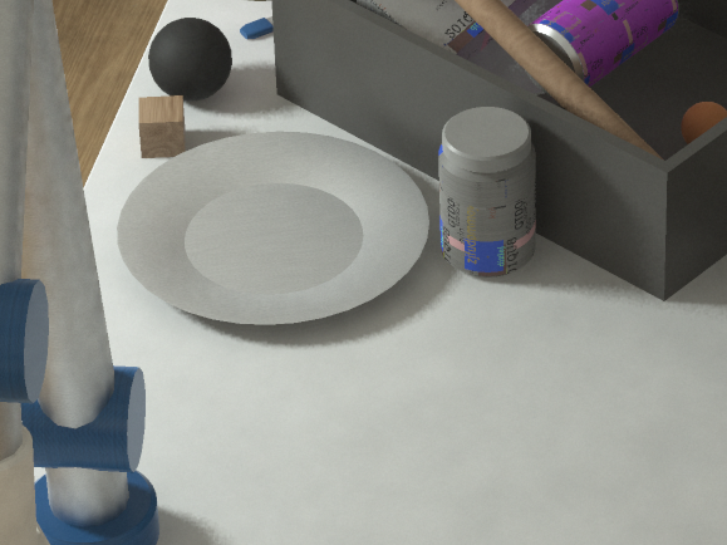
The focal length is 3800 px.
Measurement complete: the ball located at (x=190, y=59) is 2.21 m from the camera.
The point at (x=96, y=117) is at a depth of 3.22 m.
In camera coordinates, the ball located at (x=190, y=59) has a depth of 2.21 m.
